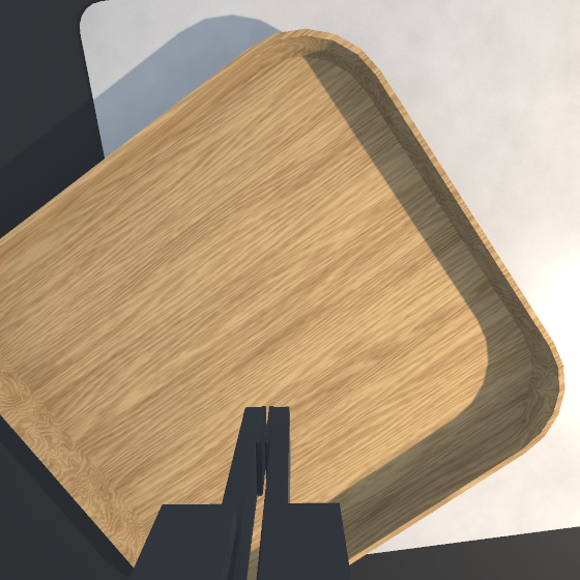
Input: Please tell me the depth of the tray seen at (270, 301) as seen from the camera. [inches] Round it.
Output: 12 inches
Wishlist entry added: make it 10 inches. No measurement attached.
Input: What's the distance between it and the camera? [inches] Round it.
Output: 12 inches
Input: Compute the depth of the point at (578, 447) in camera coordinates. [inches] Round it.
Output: 13 inches
